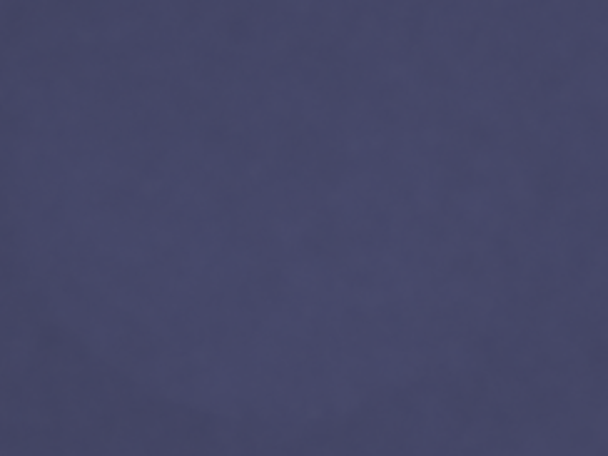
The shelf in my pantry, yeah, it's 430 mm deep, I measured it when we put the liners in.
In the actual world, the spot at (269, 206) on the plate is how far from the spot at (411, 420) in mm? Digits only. 77
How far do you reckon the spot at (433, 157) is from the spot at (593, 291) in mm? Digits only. 60
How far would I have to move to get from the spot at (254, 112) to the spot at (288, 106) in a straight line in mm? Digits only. 9
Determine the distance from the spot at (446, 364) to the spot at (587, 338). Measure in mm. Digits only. 41
